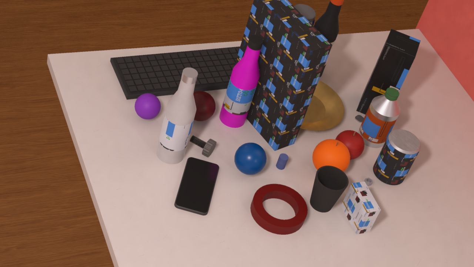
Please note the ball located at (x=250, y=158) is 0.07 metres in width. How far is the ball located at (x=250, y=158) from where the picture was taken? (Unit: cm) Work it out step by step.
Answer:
Actual size = 7.0 cm (as stated)
Edges: (234, 158), (266, 158)
Apparent size = 266 − 234 = 32 px
Focal length ≈ 860 px
Distance = focal length × actual size / apparent size = 860 × 7.0 / 32 = 188.1 cm
